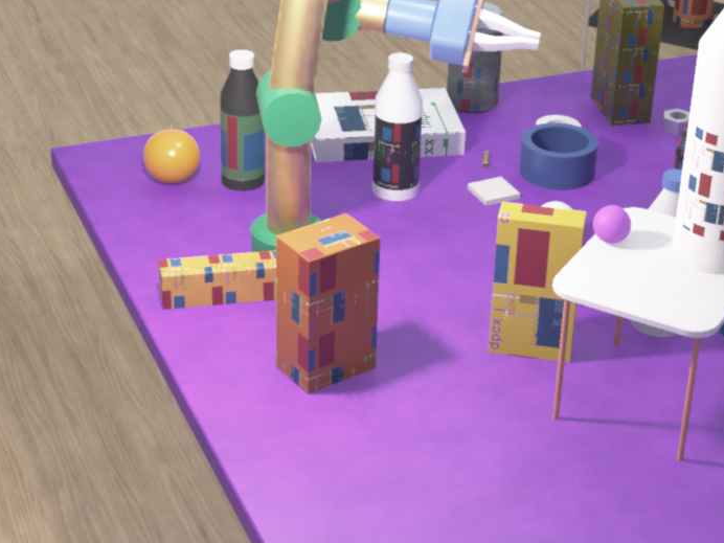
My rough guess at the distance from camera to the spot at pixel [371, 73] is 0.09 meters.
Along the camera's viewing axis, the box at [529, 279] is 1.96 meters out.
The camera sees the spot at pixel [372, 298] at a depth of 1.94 meters.
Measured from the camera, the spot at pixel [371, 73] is 4.33 meters away.
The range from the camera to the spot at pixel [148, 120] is 4.09 meters.
